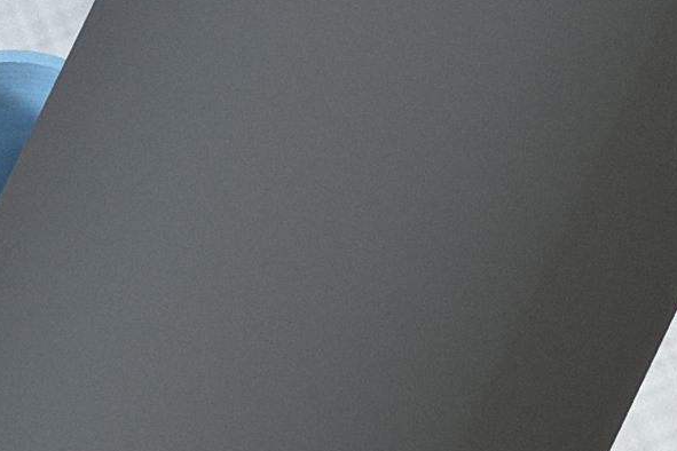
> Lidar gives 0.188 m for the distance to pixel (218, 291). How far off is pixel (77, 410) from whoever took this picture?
Roughly 0.19 m
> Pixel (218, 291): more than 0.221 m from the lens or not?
No
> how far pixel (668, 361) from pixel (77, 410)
Roughly 0.305 m
